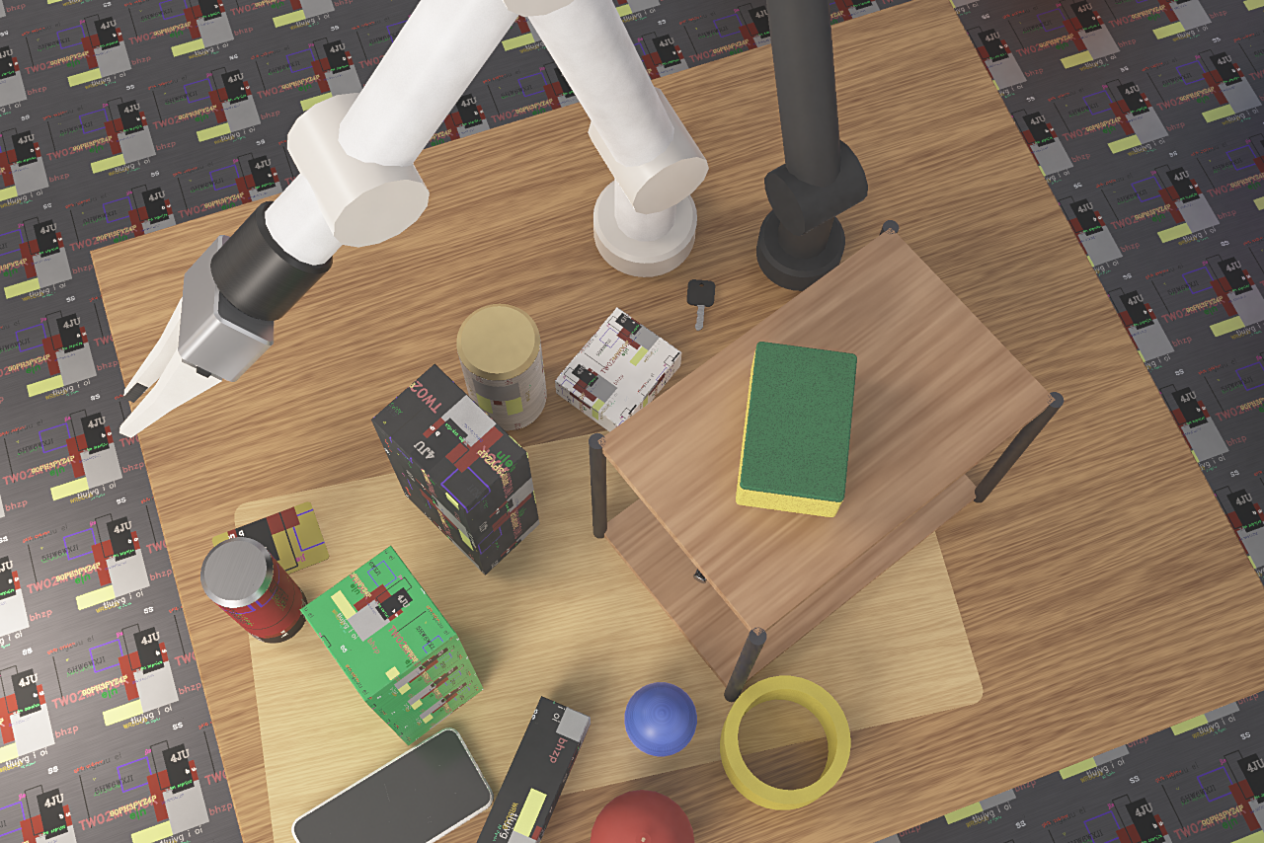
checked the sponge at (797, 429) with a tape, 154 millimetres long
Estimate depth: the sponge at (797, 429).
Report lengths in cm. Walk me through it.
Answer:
Real size: about 15.4 cm (given)
Edge pixels: (788, 511), (808, 347)
Apparent size = sqrt((808 - 788)^2 + (511 - 347)^2) = 165 px
Focal length: about 1410 px
Depth = focal length * real size / apparent size = 1410 * 15.4 / 165 = 131.6 cm
